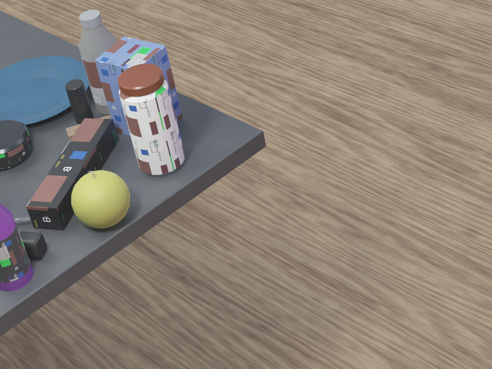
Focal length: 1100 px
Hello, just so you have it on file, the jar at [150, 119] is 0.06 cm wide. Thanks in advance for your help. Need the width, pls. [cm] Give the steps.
0.06 cm can't be right, so I'll go by the picture.
Distance ≈ 143.5 cm
Edge pixels: (128, 125), (174, 113)
Apparent size = sqrt((174 - 128)^2 + (125 - 113)^2) = 48 px
Actual size = distance * apparent size / focal length = 143.5 * 48 / 1100 = 6.3 cm
